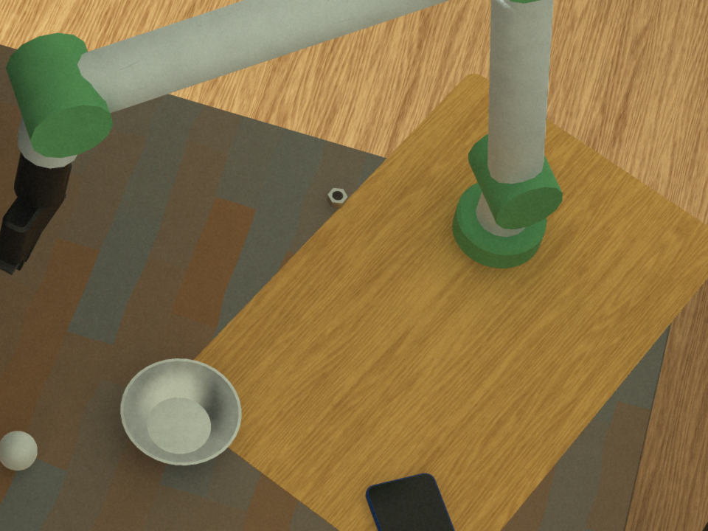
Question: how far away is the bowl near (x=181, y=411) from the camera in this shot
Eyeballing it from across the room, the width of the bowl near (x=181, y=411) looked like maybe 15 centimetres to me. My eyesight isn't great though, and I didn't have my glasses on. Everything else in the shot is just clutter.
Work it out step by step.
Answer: Real span ~ 12.3 cm
Edge pixels: (120, 411), (240, 411)
Span in the image = 240 - 120 = 120 px
Focal length ~ 2290 px
Depth = focal length * real span / span in the image = 2290 * 12.3 / 120 = 234.7 cm
